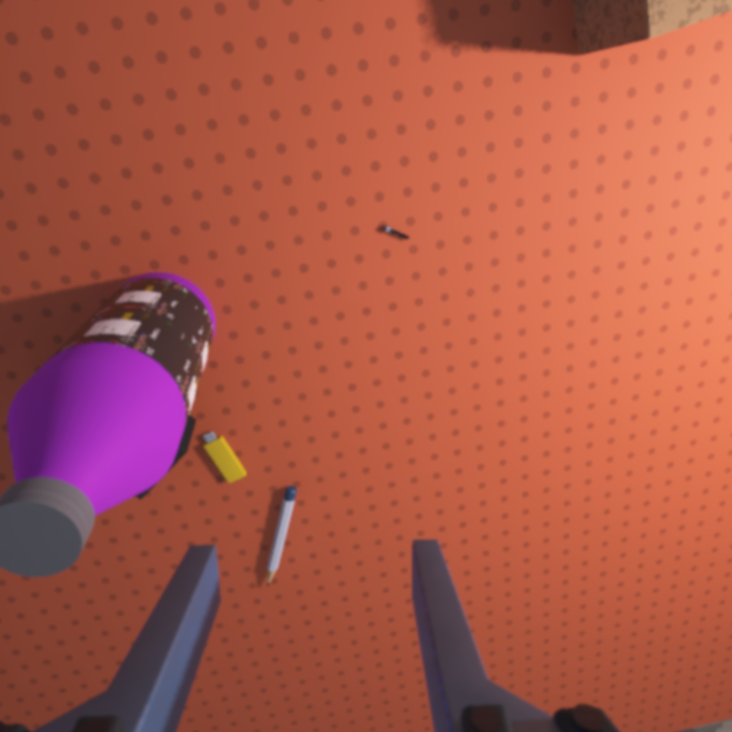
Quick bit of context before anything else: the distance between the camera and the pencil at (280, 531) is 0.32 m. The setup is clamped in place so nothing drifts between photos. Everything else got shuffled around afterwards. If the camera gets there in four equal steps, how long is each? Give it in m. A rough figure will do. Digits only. 0.08
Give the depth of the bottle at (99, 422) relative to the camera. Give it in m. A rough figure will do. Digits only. 0.15
